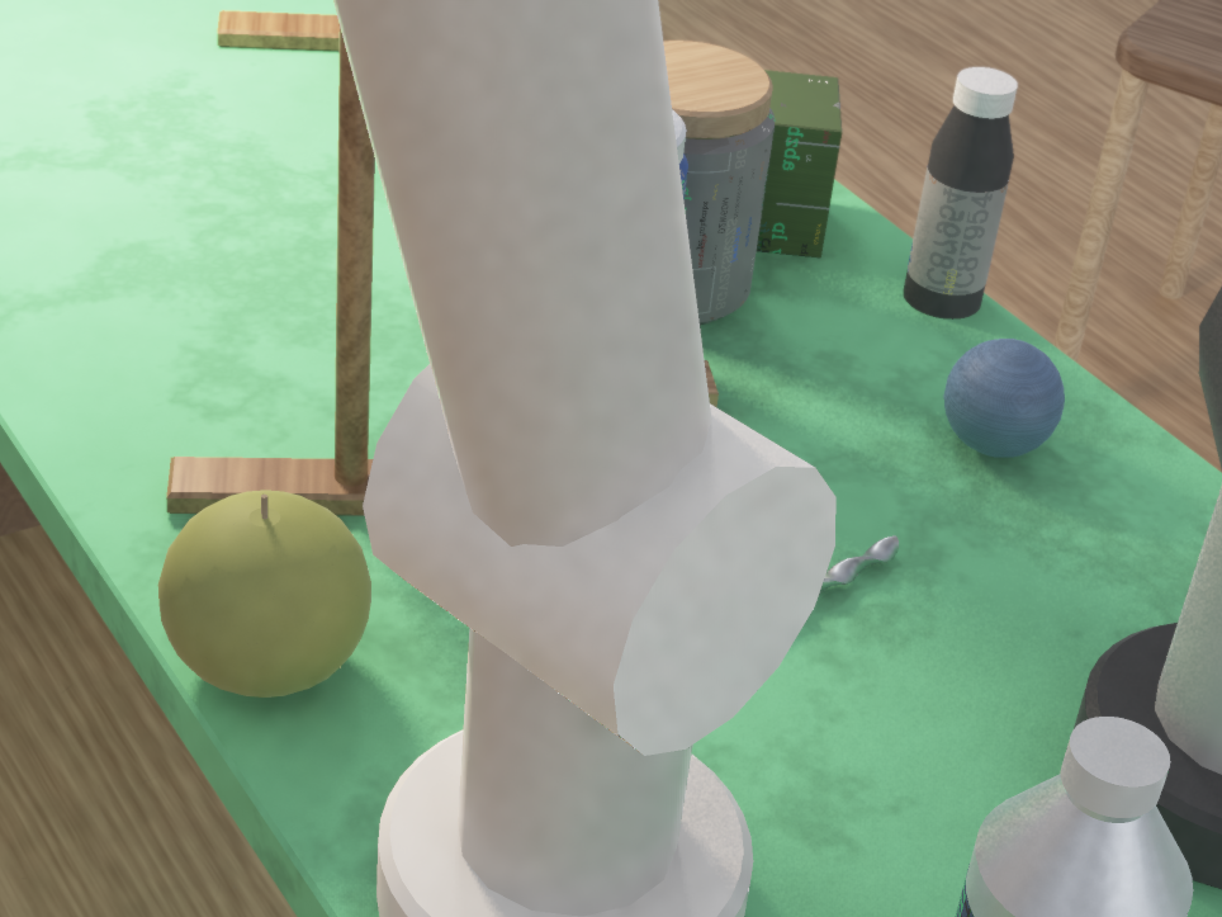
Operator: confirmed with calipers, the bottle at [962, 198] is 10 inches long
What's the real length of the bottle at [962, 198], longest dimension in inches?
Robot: No need to estimate: it's 10 inches.
